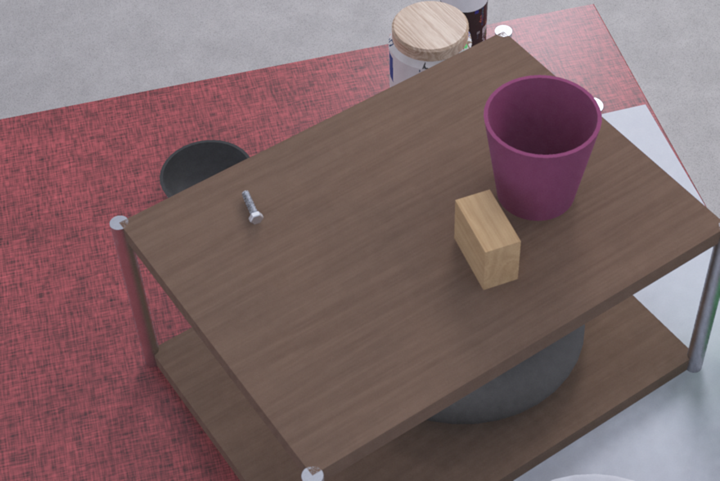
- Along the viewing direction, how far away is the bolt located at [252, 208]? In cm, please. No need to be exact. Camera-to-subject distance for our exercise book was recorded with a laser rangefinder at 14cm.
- 108cm
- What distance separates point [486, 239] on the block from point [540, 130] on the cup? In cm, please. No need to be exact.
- 13cm
